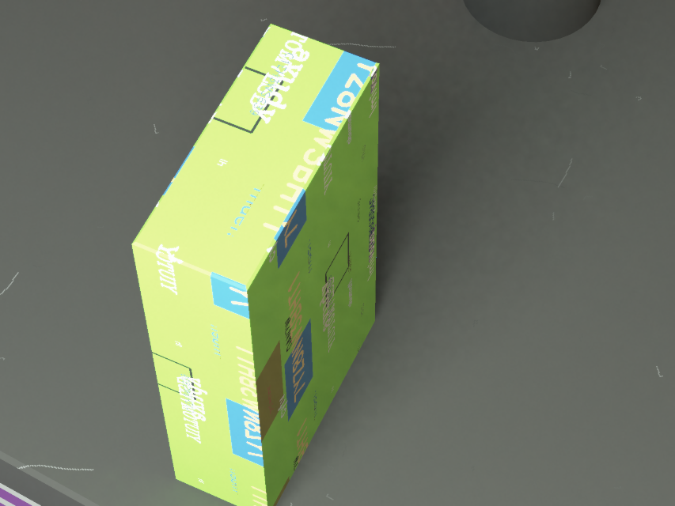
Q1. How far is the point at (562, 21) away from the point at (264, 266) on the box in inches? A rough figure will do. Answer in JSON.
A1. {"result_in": 11}

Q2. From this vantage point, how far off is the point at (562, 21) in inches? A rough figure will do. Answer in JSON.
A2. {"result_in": 30}

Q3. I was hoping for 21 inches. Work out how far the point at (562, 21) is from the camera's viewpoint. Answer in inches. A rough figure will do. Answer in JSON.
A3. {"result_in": 30}

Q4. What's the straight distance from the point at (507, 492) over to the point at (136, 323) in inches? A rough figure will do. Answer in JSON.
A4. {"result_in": 6}

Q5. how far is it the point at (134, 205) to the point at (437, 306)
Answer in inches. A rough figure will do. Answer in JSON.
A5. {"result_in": 5}

